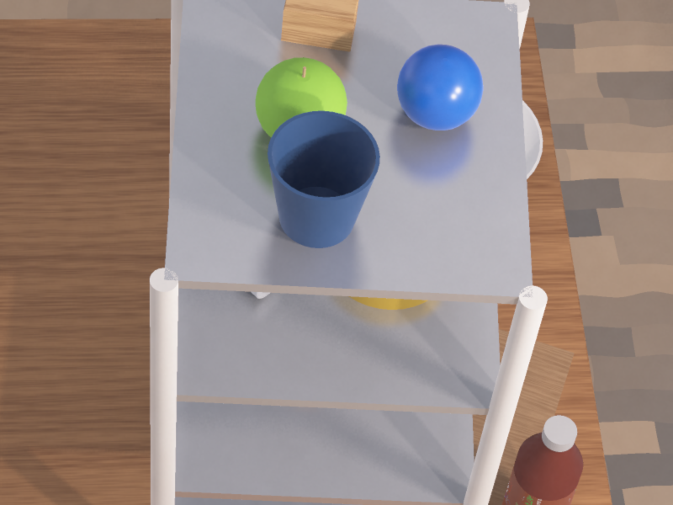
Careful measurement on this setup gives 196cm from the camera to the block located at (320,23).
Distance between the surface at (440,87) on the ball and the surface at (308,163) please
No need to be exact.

14cm.

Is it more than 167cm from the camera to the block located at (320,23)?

Yes.

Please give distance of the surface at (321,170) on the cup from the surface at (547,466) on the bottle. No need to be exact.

54cm.

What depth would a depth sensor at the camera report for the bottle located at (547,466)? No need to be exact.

223cm.

